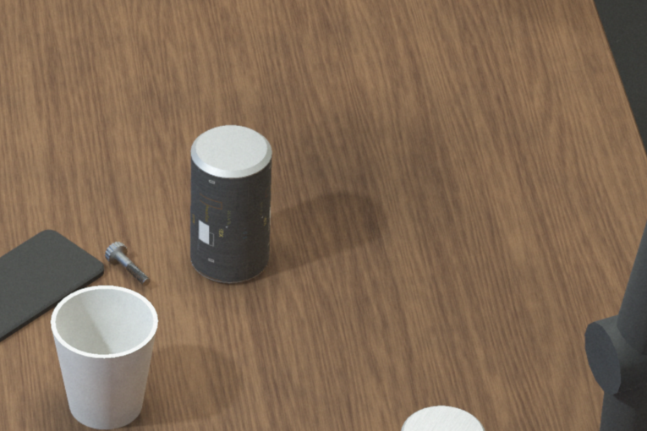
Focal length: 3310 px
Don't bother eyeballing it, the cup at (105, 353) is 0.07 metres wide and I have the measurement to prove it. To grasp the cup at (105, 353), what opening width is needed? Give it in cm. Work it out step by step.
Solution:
Physical size ≈ 7.0 cm (from the question)
Answer: 7.0 cm
